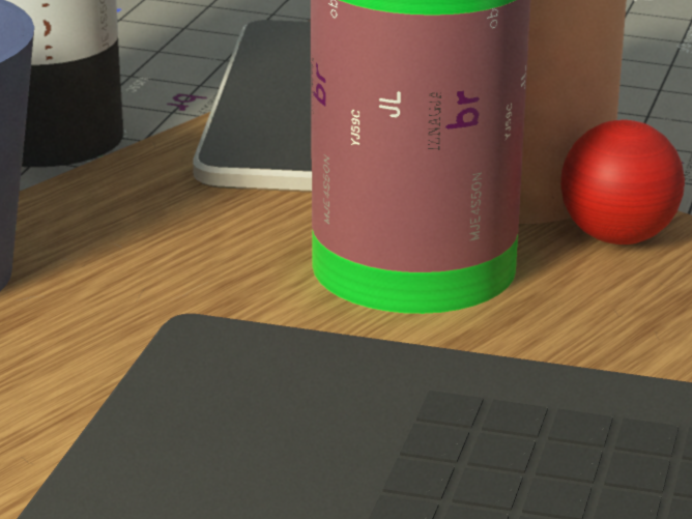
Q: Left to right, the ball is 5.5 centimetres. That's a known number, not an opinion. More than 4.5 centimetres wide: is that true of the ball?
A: yes
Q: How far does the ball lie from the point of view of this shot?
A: about 86.8 centimetres
